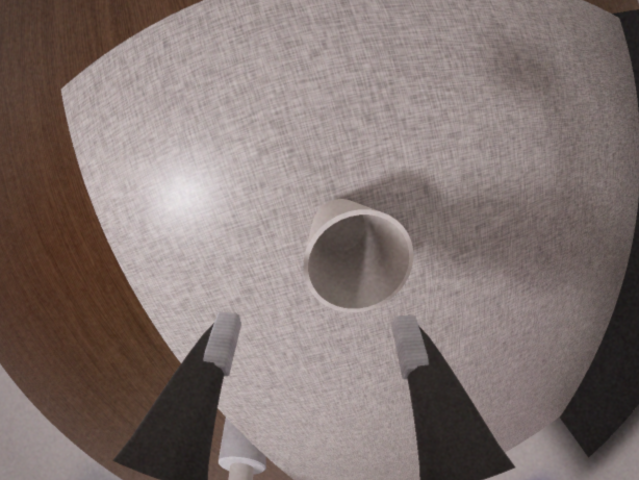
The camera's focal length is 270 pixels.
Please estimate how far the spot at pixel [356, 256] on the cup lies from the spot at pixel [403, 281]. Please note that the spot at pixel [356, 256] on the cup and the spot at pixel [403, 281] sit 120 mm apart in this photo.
120 mm.
